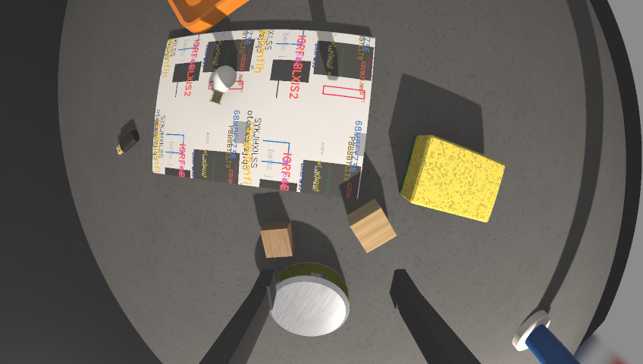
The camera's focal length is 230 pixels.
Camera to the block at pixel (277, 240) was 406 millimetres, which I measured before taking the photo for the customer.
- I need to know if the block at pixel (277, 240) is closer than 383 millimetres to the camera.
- no
